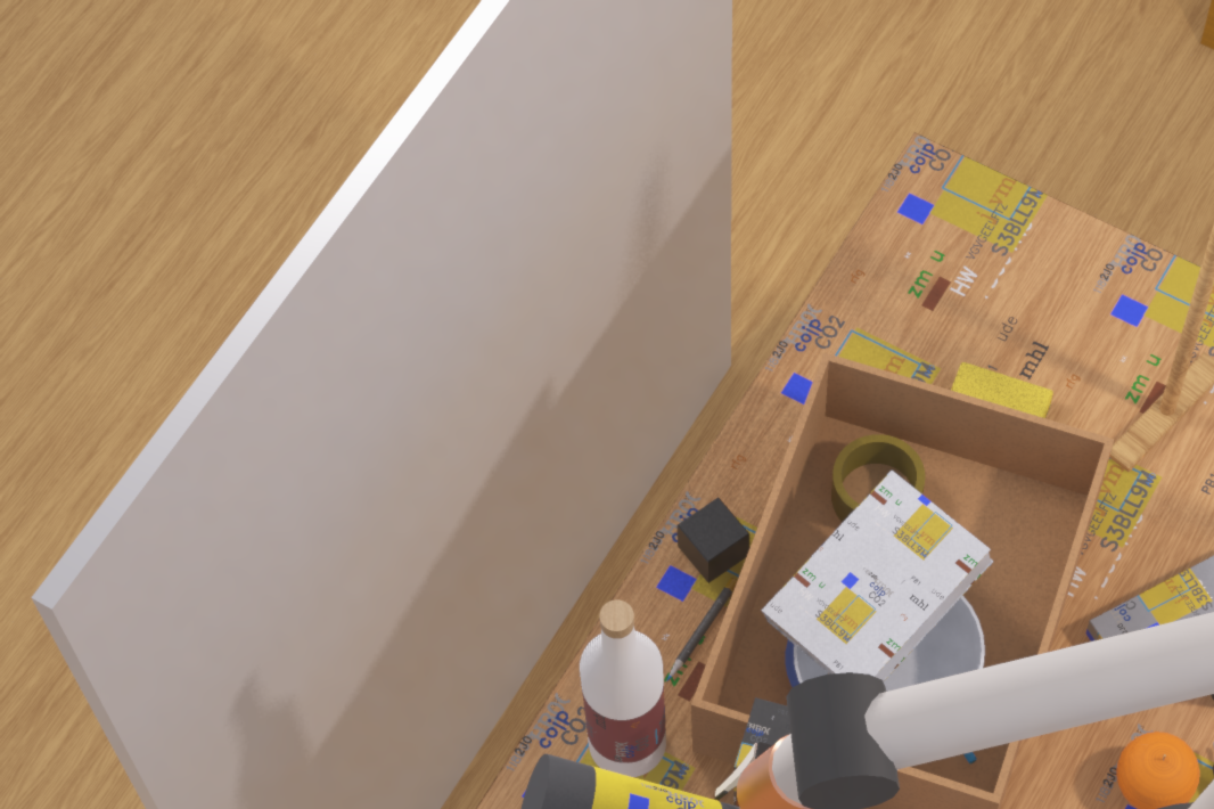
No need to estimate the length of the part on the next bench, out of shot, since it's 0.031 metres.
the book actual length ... 0.2 metres
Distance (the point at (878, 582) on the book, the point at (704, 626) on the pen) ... 0.2 metres
